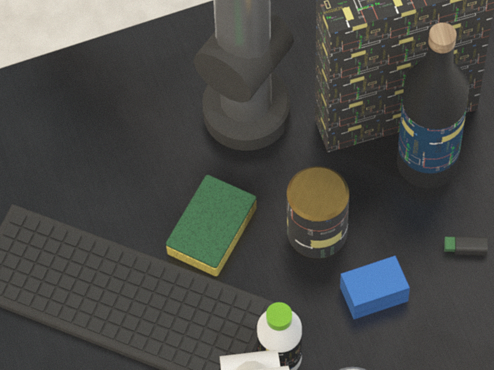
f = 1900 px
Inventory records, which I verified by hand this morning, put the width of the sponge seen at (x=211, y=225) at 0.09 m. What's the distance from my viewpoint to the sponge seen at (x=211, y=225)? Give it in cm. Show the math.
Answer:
Actual size ≈ 9.0 cm, as given
Endpoints: (185, 210), (237, 240)
Apparent size = √((237 − 185)² + (240 − 210)²) = 60 px
Depth = focal length × actual size ÷ apparent size = 1900 × 9.0 ÷ 60 = 285.0 cm
